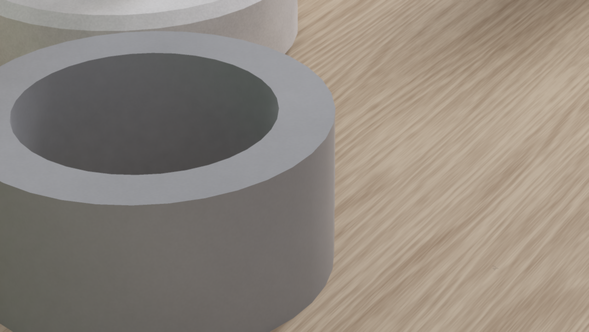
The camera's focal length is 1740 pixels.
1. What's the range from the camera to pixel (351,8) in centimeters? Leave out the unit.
67.3
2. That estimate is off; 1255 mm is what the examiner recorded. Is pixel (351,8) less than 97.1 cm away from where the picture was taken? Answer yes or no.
no
